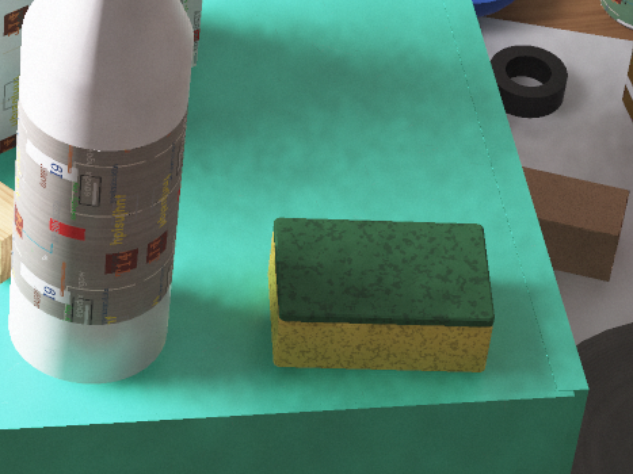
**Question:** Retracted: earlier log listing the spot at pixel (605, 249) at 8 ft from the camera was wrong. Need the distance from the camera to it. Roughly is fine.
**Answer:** About 7 ft.

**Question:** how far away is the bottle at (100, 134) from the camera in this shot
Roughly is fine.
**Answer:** About 5 ft.

